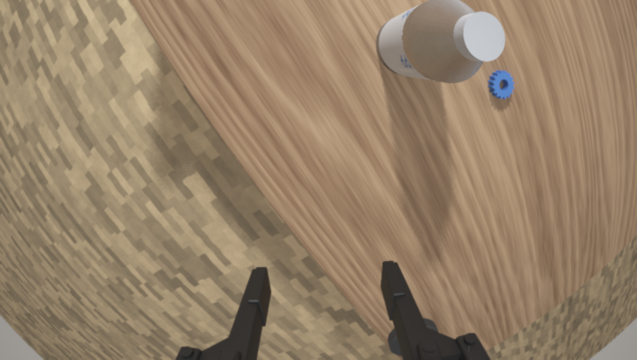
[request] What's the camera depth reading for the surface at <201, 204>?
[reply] 124.2 centimetres
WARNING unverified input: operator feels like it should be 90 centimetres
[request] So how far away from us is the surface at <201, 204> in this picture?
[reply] 124.2 centimetres
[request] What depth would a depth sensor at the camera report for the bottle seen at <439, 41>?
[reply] 16.5 centimetres
